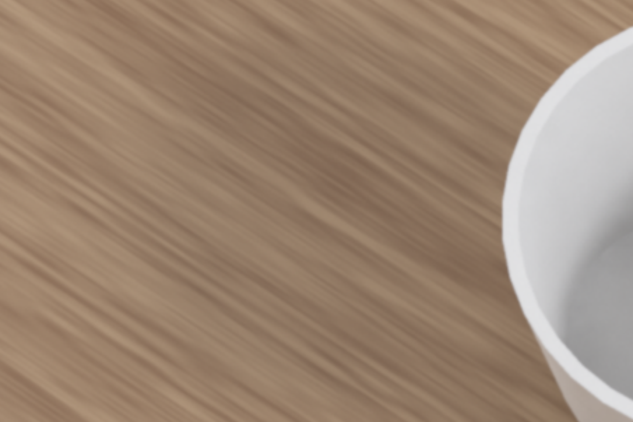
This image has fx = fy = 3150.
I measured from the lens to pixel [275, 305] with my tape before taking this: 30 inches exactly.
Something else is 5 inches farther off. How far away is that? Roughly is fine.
35 inches
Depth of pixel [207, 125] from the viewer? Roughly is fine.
roughly 31 inches
